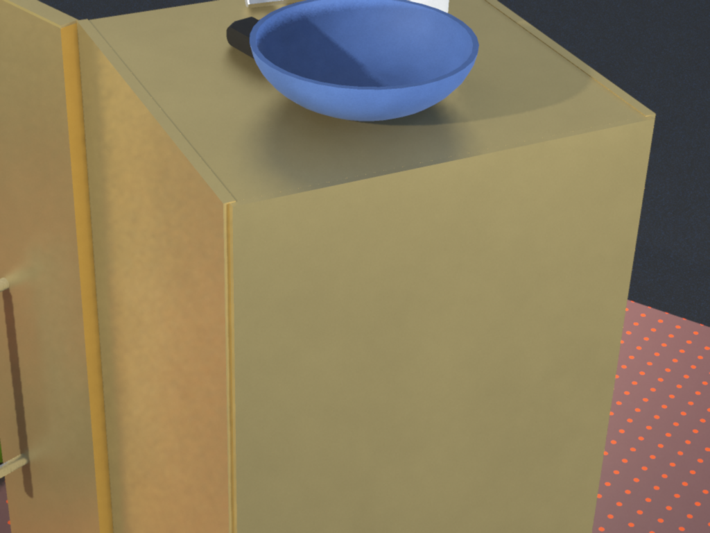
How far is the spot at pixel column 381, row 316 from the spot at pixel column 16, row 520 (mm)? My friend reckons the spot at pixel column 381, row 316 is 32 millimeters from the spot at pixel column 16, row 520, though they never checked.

485 millimeters.

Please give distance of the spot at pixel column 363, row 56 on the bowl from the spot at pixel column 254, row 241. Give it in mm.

155 millimeters.

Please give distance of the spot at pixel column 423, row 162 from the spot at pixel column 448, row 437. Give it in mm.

171 millimeters.

